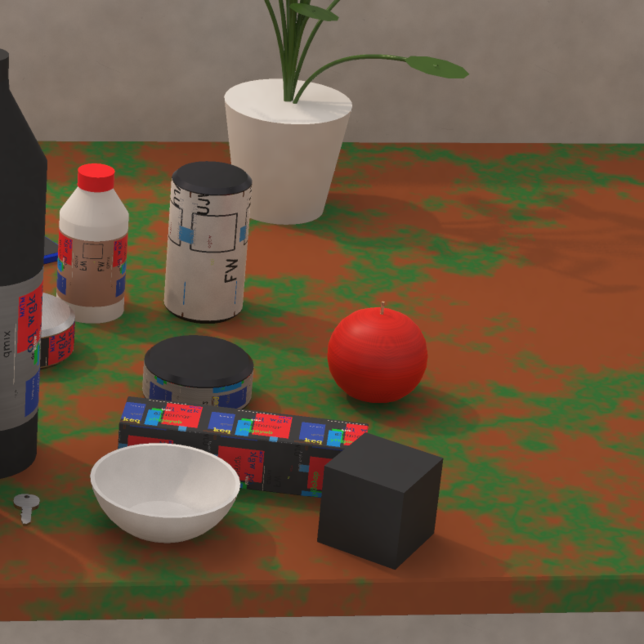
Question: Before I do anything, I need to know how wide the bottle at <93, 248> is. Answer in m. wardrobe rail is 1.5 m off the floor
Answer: 0.06 m

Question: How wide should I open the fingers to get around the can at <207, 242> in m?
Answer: 0.07 m

